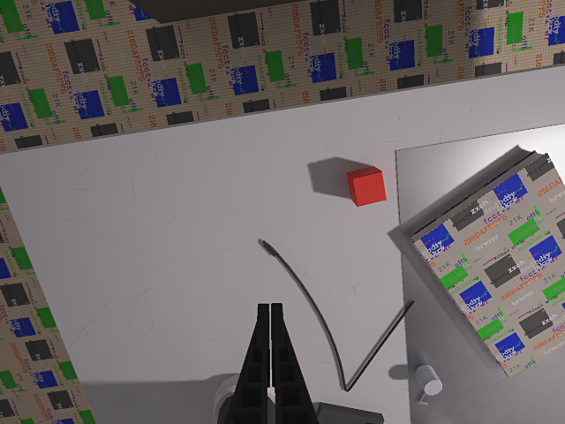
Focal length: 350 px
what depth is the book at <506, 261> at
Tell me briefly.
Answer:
That's 0.392 m.
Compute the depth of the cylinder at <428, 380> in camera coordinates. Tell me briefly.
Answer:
Depth: 0.429 m.
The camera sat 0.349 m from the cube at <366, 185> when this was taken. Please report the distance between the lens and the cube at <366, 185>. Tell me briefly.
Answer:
The camera is 0.349 m from the cube at <366, 185>.
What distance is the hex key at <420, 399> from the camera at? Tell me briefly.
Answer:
The camera is 0.465 m from the hex key at <420, 399>.
